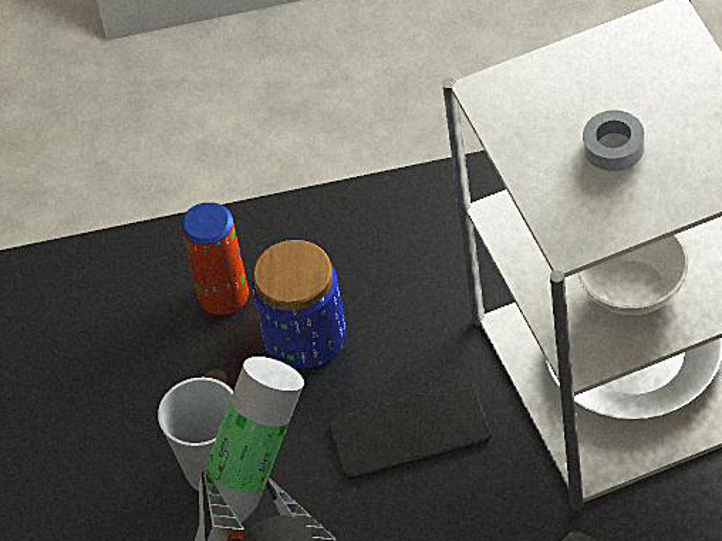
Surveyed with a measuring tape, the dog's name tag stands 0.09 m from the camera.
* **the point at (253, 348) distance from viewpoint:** 3.25 m
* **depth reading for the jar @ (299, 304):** 3.14 m
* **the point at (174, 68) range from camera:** 4.61 m
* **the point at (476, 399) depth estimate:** 3.18 m
